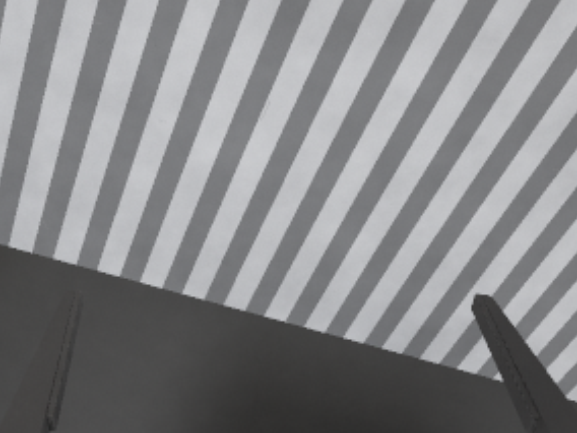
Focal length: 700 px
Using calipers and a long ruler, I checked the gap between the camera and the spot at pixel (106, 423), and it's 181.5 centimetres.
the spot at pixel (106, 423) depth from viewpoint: 181.5 centimetres.
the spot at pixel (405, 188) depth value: 45.4 centimetres.
